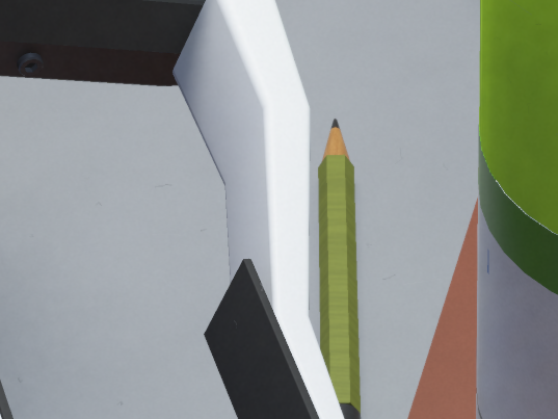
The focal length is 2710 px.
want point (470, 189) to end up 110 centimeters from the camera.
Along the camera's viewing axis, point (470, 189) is 79.5 centimeters out.
